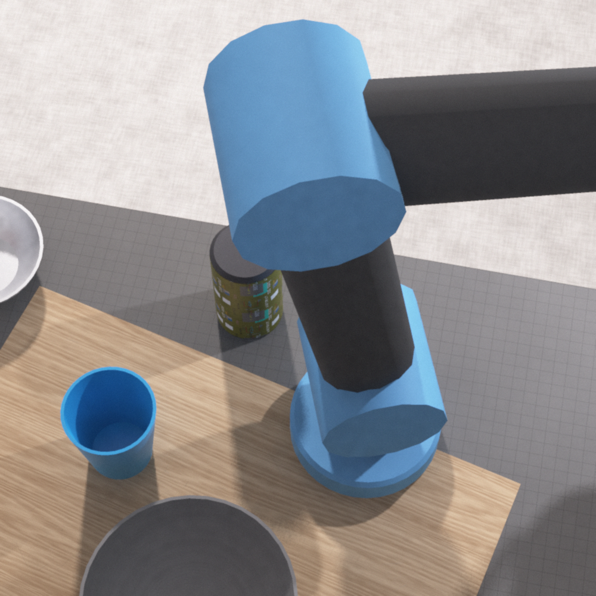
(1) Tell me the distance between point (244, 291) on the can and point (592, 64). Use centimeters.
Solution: A string stretched from point (244, 291) on the can to point (592, 64) would measure 159 centimetres.
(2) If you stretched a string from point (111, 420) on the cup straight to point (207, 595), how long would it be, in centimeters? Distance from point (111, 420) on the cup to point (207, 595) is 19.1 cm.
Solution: A straight line from point (111, 420) on the cup to point (207, 595) would be 19.1 centimetres long.
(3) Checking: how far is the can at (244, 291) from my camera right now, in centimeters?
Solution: The scene depth at the can at (244, 291) is 123.5 centimetres.
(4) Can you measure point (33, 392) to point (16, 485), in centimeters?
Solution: Measured in 3D, the distance from point (33, 392) to point (16, 485) is 9.4 centimetres.
